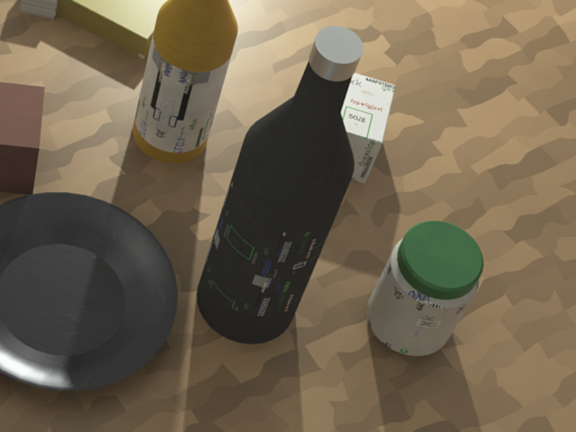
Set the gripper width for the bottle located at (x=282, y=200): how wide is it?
About 7.4 cm.
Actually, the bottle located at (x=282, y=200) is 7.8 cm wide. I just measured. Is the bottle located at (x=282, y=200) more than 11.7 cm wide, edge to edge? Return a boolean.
false
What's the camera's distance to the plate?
Depth: 124.6 cm.
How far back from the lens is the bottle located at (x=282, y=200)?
That's 109.1 cm.
